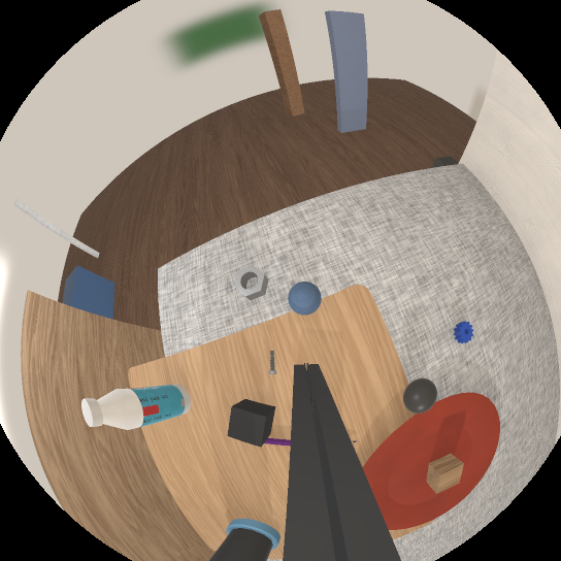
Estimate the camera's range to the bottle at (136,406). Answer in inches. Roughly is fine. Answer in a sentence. I'd say 6 inches.
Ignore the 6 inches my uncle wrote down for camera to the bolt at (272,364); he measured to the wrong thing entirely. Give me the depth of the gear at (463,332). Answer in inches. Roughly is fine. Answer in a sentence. That's 7 inches.
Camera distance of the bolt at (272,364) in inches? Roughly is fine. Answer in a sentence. It's roughly 9 inches from the lens.
